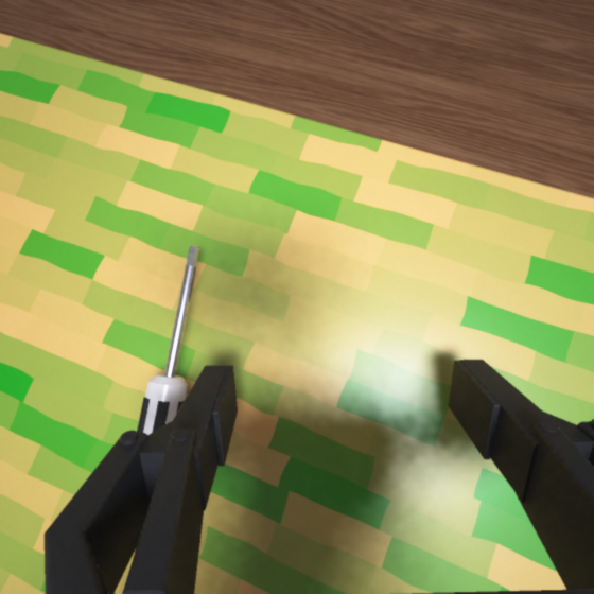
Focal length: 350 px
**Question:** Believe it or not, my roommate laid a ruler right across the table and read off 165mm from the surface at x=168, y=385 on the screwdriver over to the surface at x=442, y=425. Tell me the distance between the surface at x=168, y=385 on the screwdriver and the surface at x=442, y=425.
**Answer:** 165mm.

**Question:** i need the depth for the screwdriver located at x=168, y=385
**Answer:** 207mm.

